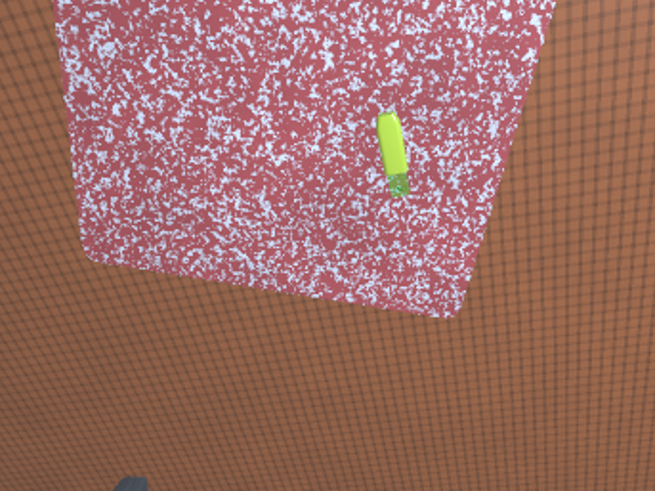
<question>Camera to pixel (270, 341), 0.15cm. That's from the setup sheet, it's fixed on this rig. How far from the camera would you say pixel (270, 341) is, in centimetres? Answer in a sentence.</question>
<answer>I think there's been a mix-up: it looks like 38.6cm, not 0.15cm.</answer>
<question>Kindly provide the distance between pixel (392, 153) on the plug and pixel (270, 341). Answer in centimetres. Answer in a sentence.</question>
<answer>That's roughly 17.5cm.</answer>
